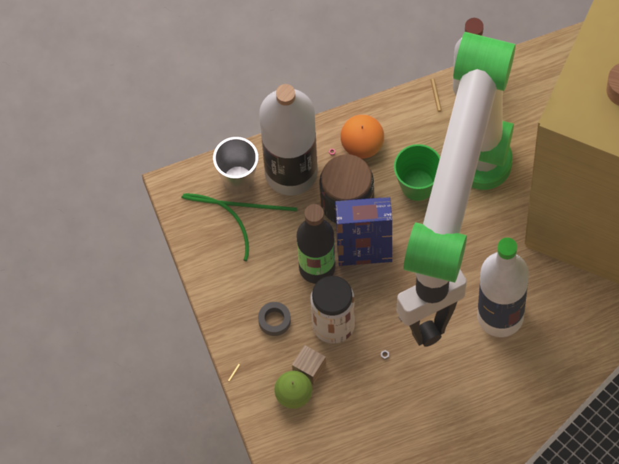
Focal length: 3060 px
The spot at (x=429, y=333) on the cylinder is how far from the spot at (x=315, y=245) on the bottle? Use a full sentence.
Measured point to point, the spot at (x=315, y=245) on the bottle and the spot at (x=429, y=333) on the cylinder are 0.23 m apart.
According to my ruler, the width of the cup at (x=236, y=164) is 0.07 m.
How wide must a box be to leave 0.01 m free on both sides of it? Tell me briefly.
It works out to 0.09 m.
